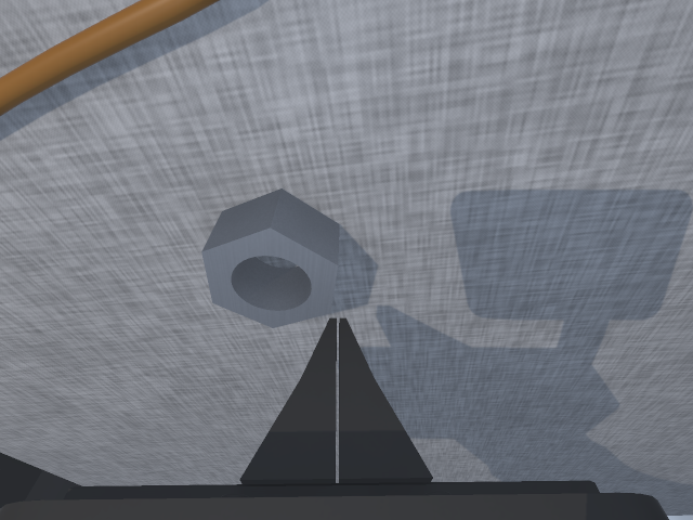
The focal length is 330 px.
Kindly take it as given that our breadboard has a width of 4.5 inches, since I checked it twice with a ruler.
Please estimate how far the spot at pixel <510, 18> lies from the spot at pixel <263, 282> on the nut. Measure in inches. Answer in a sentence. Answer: I'd say 3.9 inches.
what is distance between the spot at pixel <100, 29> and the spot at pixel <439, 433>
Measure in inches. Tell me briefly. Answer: About 10.4 inches apart.
